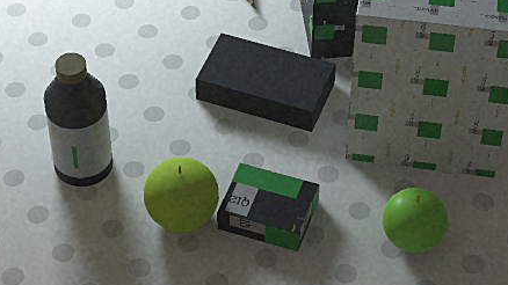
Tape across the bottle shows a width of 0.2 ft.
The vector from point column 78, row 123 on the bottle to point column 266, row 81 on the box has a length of 0.8 ft.
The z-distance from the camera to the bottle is 4.9 ft.
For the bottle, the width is 0.2 ft.
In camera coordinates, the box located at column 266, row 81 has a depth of 5.3 ft.
